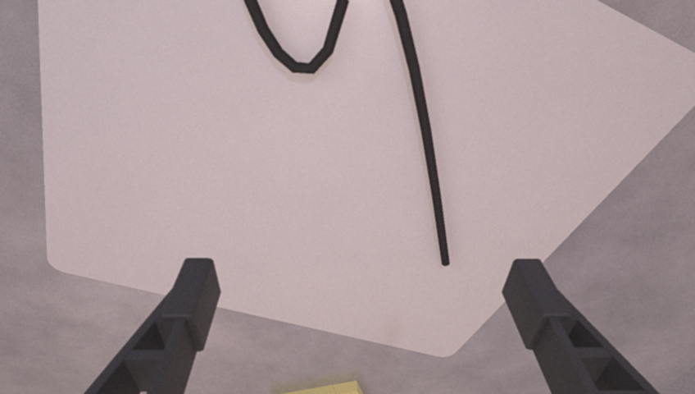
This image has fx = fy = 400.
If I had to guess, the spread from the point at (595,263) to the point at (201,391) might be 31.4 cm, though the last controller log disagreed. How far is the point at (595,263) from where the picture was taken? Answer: approx. 27.2 cm
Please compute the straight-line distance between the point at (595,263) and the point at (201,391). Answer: approx. 33.8 cm
